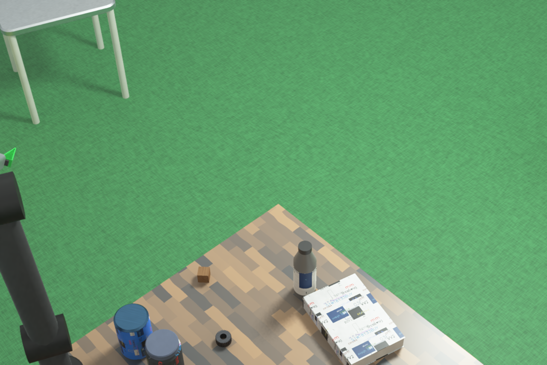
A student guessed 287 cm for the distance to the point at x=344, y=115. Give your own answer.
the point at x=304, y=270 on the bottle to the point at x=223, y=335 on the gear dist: 23 cm
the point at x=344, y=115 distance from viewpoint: 345 cm
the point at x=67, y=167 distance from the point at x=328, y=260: 158 cm
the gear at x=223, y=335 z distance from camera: 185 cm
